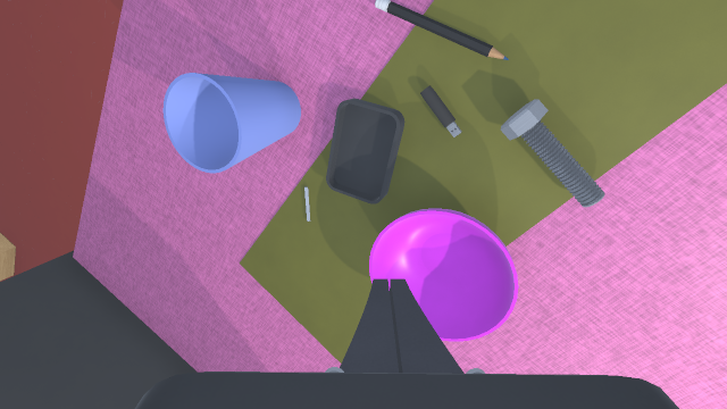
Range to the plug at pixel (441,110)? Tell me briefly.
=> Around 12.8 inches.
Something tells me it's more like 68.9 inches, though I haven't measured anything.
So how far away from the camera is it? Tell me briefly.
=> Roughly 12.8 inches.
